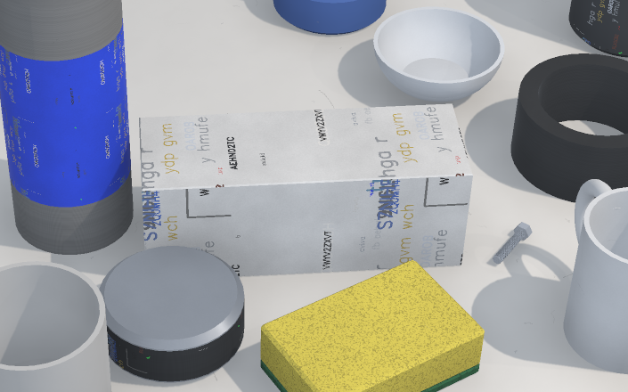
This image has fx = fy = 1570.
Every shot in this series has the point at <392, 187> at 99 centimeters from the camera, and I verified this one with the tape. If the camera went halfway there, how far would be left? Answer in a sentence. It works out to 49.5 centimeters.
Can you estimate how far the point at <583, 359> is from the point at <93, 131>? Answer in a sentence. The Euclidean distance from the point at <93, 131> to the point at <583, 359> measures 33.6 centimeters.
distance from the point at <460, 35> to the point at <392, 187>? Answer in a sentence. The direct distance between the point at <460, 35> and the point at <392, 187> works out to 25.4 centimeters.
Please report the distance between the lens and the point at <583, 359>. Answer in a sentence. The camera sees the point at <583, 359> at a depth of 98.3 centimeters.
